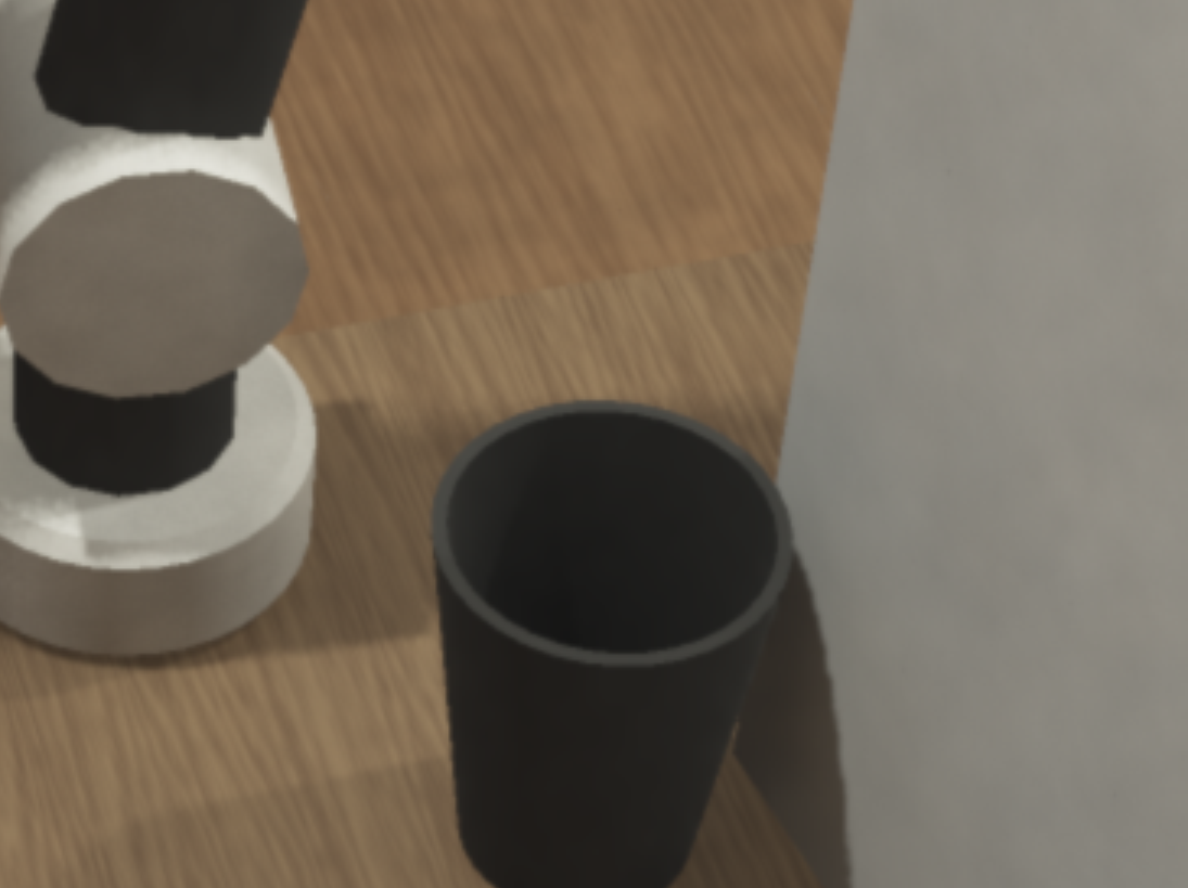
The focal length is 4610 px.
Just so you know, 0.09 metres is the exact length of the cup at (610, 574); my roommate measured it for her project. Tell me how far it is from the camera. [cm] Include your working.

Physical size = 9.0 cm (as stated)
Opposite edges: (489, 882), (656, 407)
Apparent size = √((656 − 489)² + (882 − 407)²) = 504 px
Depth = focal length × physical size / apparent size = 4610 × 9.0 / 504 = 82.3 cm
